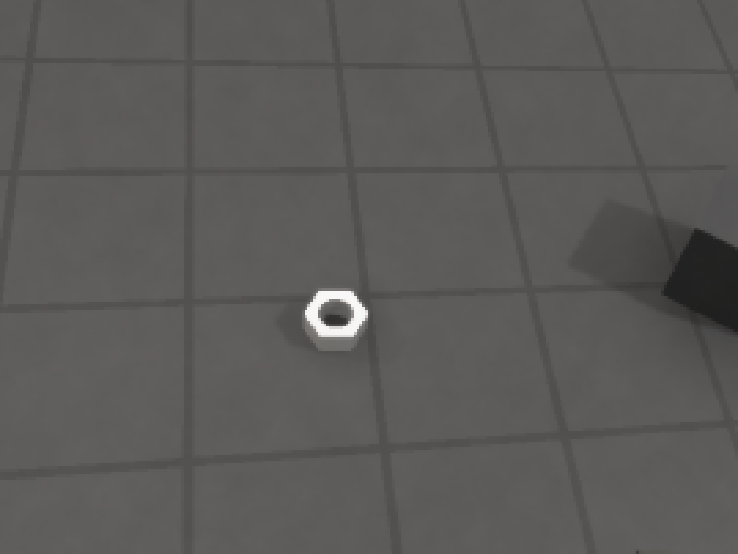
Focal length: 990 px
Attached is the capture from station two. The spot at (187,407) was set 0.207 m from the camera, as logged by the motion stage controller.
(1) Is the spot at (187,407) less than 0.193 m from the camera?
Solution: Nope.
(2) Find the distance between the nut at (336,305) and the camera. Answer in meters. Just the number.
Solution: 0.22
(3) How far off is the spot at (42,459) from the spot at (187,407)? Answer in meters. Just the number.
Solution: 0.029
